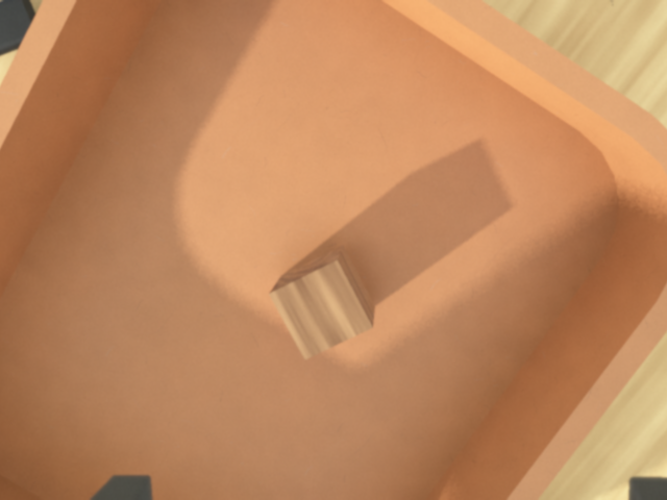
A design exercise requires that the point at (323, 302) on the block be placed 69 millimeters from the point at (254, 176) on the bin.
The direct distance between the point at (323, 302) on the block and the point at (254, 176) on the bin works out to 53 millimeters.
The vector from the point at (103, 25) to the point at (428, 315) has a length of 141 millimeters.
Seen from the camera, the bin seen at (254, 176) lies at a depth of 247 millimeters.
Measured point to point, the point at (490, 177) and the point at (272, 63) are 84 millimeters apart.
